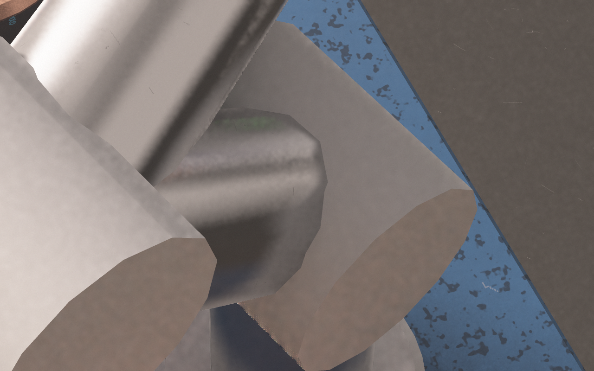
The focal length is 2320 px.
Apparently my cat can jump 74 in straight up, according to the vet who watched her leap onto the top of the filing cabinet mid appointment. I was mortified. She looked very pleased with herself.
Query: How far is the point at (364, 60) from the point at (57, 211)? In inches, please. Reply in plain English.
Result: The distance from the point at (364, 60) to the point at (57, 211) is 15.4 in.
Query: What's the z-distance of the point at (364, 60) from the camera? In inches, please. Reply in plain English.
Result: Relative to the camera, the point at (364, 60) sits at a depth of 36.6 in.
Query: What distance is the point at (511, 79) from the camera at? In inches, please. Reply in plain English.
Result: The distance from the camera to the point at (511, 79) is 78.8 in.
